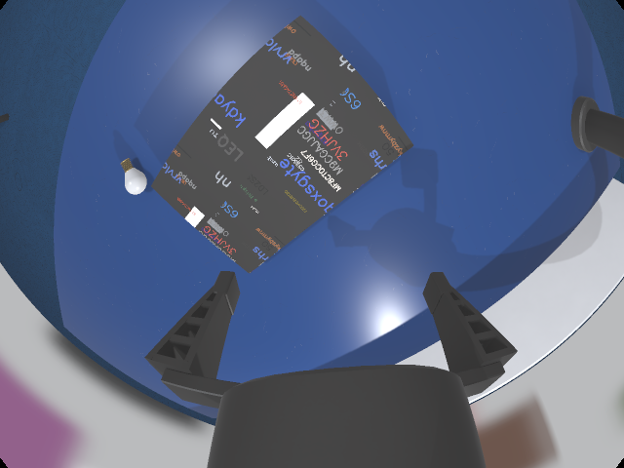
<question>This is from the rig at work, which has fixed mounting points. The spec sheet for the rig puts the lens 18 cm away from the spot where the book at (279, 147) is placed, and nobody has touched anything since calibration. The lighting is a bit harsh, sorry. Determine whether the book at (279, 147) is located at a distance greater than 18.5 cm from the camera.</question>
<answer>Nope.</answer>
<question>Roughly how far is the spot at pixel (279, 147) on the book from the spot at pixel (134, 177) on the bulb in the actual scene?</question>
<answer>16.6 cm.</answer>
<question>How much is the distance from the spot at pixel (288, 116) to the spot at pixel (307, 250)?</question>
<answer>14.9 cm.</answer>
